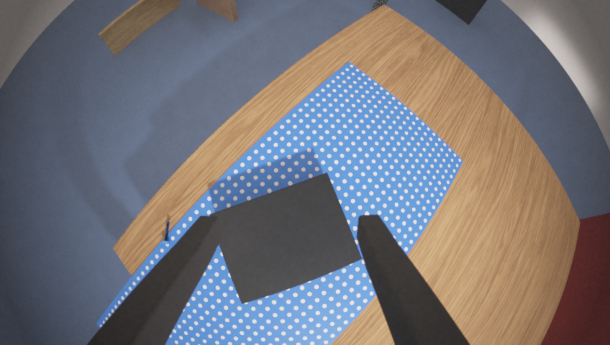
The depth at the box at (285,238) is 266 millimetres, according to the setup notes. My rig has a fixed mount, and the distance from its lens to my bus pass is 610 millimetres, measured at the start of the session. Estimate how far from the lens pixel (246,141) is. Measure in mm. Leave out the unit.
345
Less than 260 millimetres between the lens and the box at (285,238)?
No.
